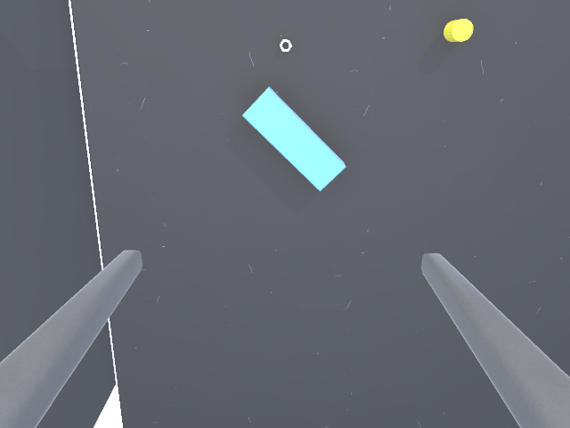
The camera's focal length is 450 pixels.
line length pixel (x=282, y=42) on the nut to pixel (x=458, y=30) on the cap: 150 millimetres
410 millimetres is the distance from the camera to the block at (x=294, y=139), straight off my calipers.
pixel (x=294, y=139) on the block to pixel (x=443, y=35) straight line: 162 millimetres
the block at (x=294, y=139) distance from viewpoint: 410 millimetres
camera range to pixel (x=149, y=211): 458 millimetres
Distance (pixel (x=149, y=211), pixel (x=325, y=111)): 205 millimetres
